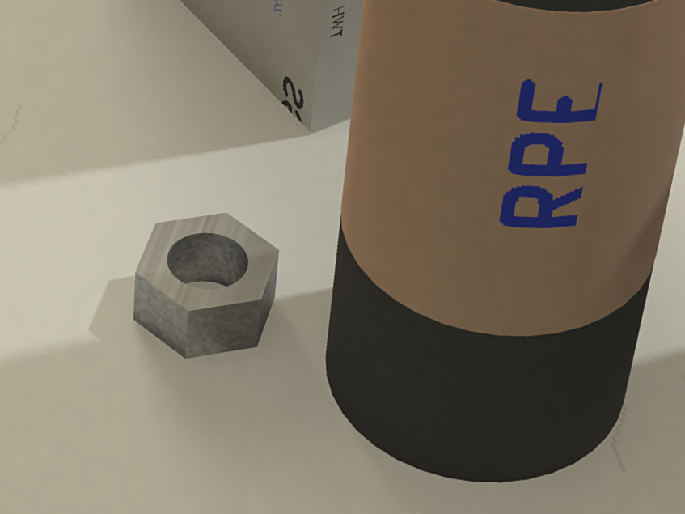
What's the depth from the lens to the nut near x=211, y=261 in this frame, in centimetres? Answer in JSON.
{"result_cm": 56.6}
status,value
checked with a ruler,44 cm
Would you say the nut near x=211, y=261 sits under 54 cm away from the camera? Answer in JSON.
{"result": true}
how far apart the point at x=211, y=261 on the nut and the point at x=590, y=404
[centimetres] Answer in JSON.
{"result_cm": 6.6}
